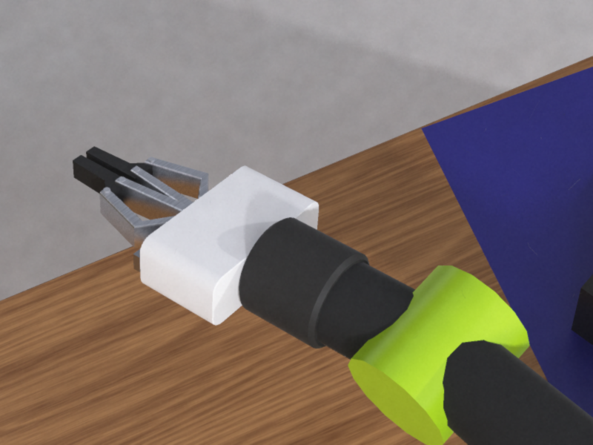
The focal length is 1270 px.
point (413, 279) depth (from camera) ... 103 centimetres
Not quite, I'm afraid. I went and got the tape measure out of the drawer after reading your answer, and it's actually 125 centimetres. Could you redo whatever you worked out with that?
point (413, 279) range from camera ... 125 centimetres
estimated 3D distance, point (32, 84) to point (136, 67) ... 23 centimetres
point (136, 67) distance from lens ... 278 centimetres
